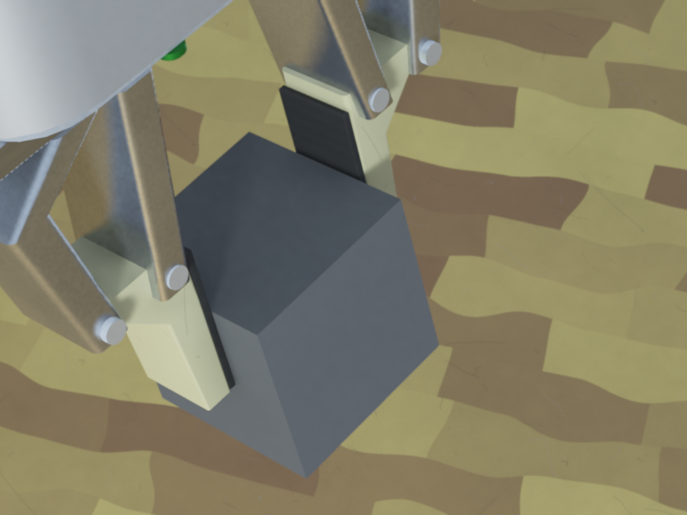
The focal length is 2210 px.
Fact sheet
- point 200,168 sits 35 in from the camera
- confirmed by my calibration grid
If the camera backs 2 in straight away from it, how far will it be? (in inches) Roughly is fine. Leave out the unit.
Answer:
37
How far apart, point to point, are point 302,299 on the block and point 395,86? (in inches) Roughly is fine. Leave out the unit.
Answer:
2
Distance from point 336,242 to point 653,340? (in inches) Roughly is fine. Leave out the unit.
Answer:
18
